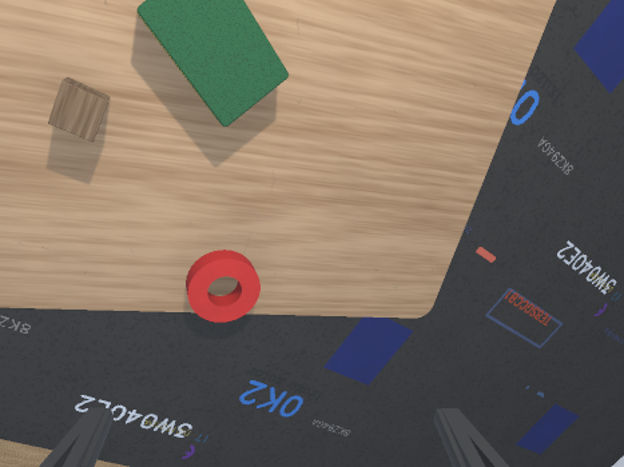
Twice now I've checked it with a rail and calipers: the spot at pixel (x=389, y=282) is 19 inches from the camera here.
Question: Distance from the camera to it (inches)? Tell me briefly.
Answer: Depth: 19 inches.

